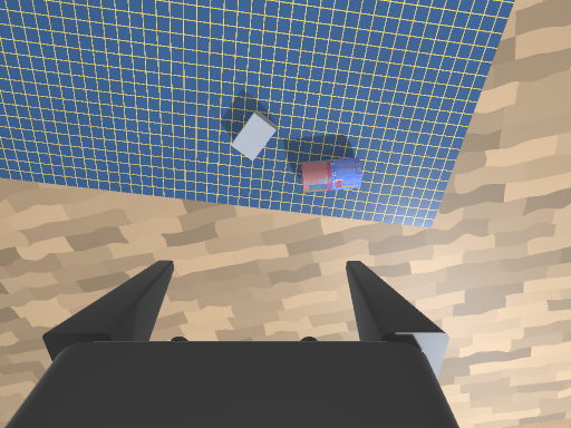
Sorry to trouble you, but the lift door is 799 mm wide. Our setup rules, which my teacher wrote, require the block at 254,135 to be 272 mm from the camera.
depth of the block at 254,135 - 344 mm.
